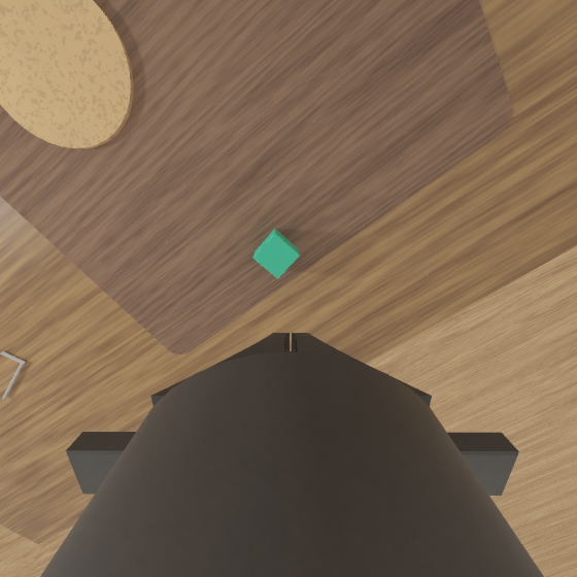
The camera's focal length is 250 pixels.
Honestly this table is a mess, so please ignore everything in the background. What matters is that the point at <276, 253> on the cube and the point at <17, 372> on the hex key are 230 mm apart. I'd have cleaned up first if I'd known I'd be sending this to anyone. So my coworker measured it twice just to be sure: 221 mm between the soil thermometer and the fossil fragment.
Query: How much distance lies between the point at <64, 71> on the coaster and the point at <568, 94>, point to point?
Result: Straight line: 292 mm.
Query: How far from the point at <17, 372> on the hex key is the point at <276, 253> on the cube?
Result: The stated value is 230 mm.
